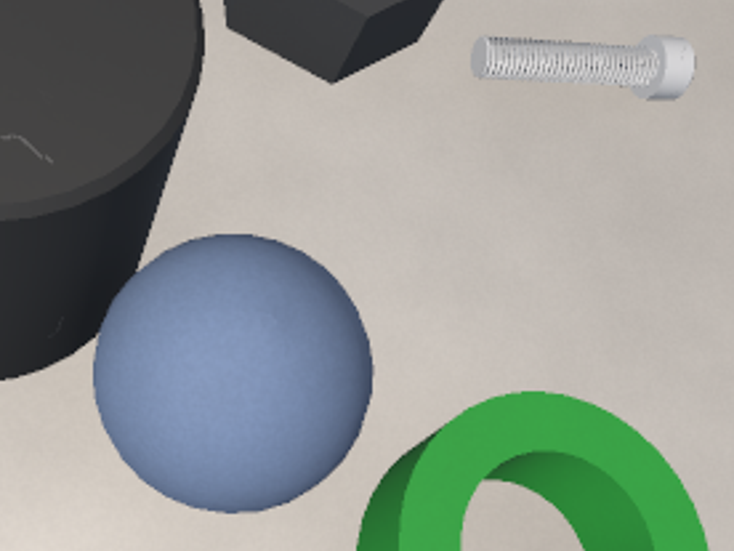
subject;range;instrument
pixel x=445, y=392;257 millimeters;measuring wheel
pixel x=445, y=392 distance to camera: 257 millimeters
